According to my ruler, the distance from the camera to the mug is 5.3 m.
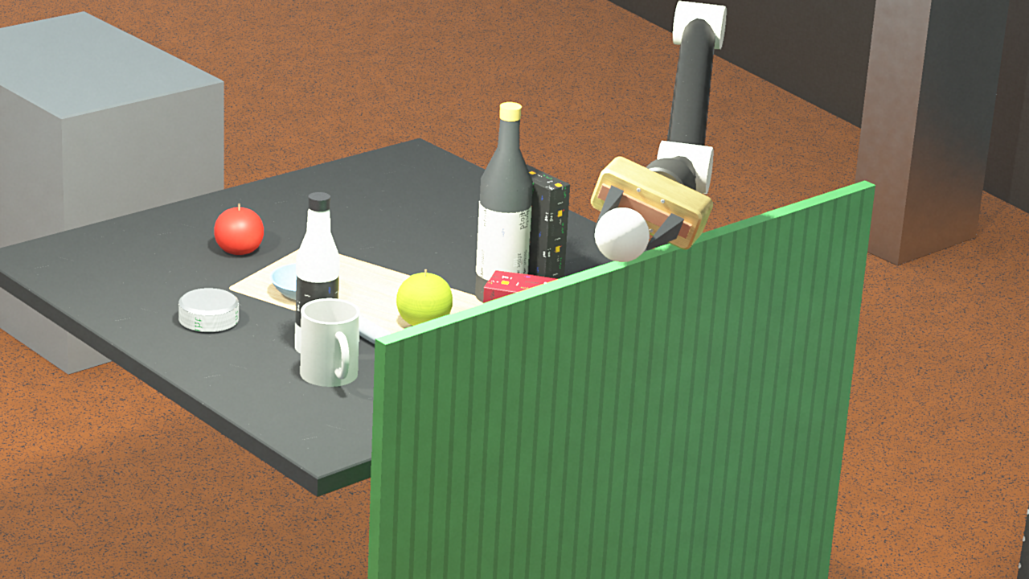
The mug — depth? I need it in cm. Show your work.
Depth ~ 530.0 cm (as stated)
There's nothing to calculate: the depth is 530.0 cm.
